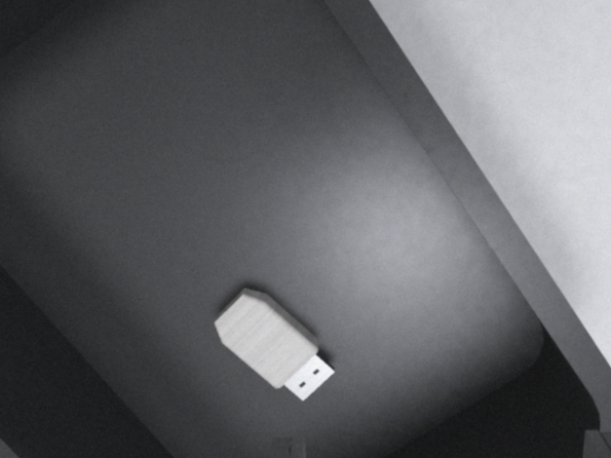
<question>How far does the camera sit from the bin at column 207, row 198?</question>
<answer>8 inches</answer>
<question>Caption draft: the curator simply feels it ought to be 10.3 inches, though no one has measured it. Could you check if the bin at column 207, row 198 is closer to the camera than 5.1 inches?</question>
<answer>No</answer>
